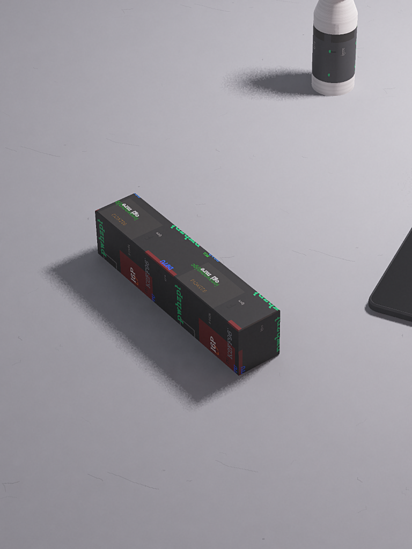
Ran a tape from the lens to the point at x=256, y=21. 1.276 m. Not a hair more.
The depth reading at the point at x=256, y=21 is 1.276 m.
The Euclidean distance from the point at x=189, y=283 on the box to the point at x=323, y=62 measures 0.276 m.
